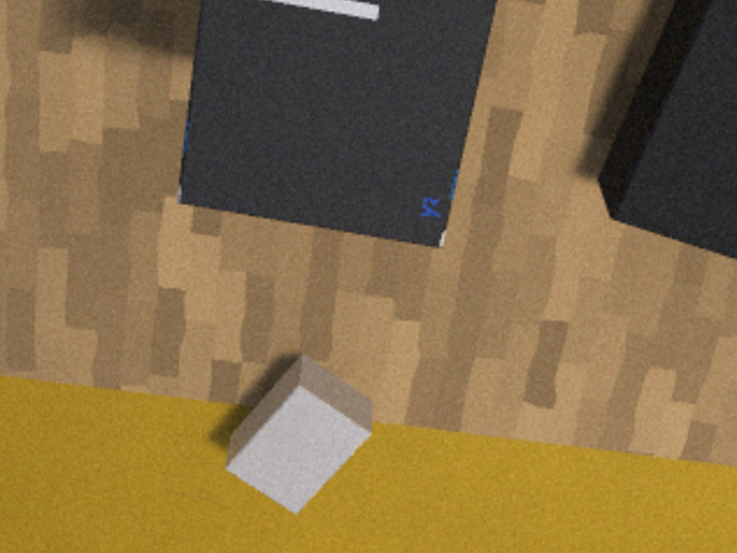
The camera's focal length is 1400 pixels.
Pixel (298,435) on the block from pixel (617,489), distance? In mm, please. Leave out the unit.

109

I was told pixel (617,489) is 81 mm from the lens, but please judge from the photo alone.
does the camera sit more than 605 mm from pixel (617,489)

no

